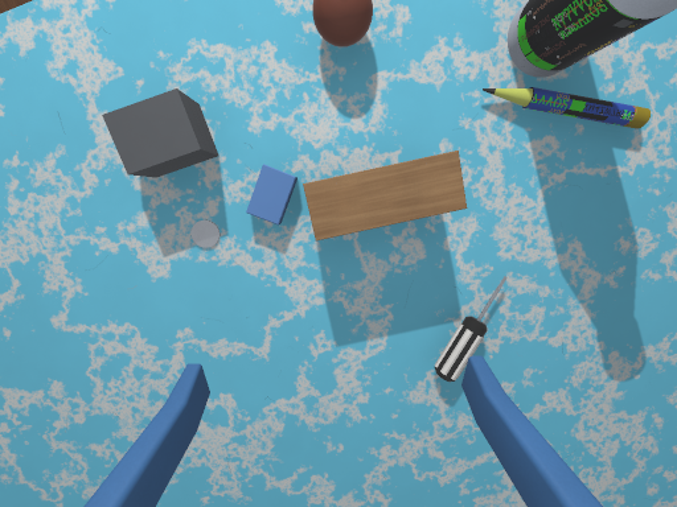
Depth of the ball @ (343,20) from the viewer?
It's about 9.1 in away.

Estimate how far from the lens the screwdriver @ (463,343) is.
11.5 in, roughly.

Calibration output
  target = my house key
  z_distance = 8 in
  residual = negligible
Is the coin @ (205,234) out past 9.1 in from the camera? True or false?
True.

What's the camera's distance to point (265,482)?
Depth: 13 in.

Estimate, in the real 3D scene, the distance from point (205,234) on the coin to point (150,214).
Somewhere around 1.9 in.

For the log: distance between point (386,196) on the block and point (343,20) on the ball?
About 4.8 in.

